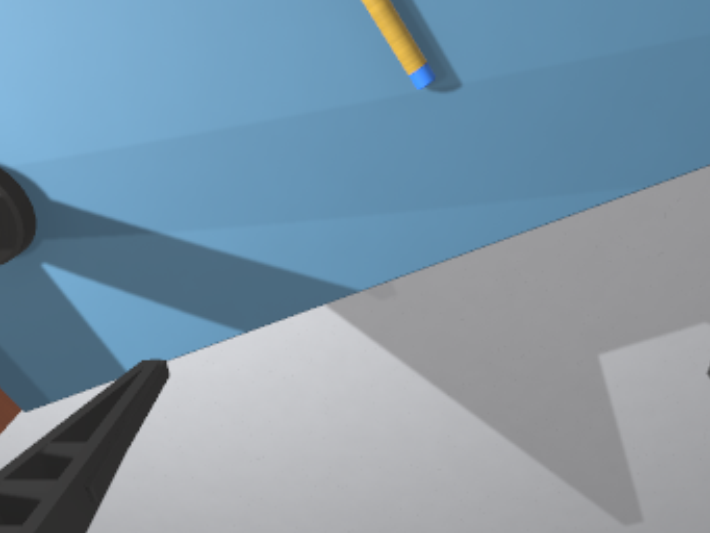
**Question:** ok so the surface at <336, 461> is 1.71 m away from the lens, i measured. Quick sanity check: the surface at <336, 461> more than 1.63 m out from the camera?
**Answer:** yes

